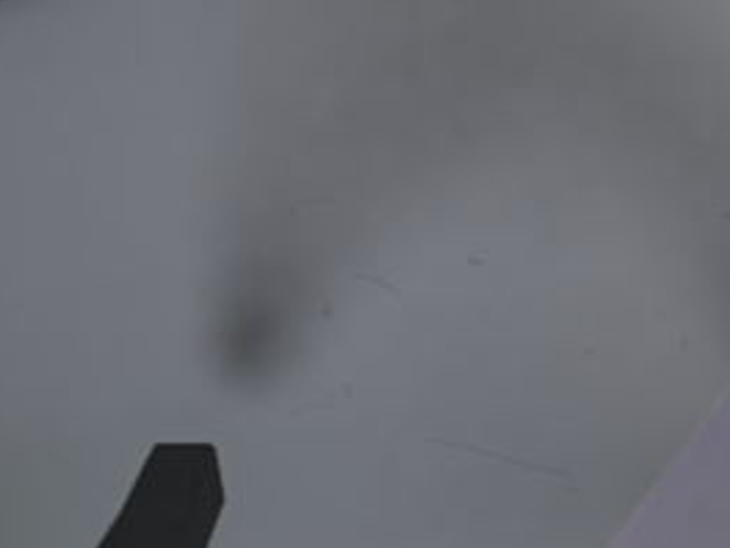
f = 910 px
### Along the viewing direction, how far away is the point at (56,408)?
5.2 inches

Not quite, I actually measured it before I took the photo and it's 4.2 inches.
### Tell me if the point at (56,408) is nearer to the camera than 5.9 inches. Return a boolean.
true

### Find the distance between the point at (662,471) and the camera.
3.8 inches

